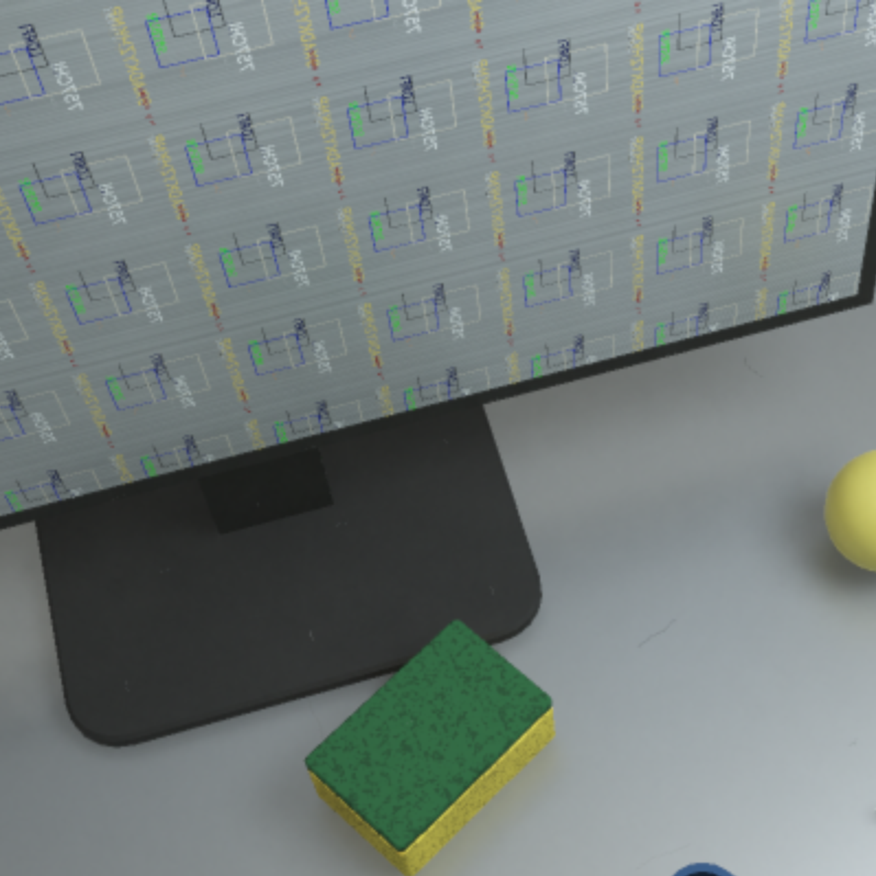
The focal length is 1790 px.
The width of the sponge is 6.7 cm.
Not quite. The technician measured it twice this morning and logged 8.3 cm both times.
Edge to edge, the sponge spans 8.3 cm.
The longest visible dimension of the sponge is 11.8 cm.
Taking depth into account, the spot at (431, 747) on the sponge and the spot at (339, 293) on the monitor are 24.1 cm apart.
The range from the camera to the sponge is 93.6 cm.
